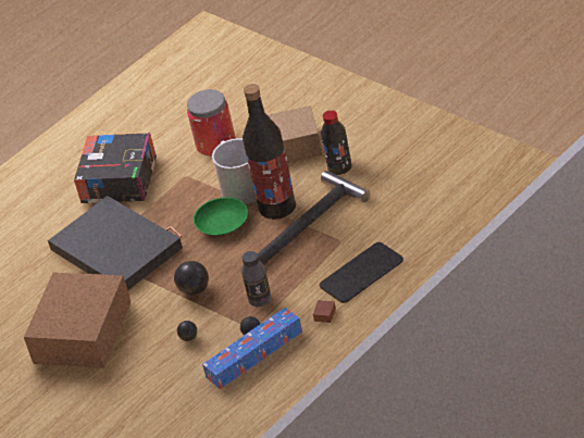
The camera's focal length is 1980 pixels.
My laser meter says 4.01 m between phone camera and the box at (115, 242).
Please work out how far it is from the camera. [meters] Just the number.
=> 4.01
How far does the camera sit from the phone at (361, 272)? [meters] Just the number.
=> 3.86
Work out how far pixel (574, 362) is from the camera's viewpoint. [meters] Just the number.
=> 3.98
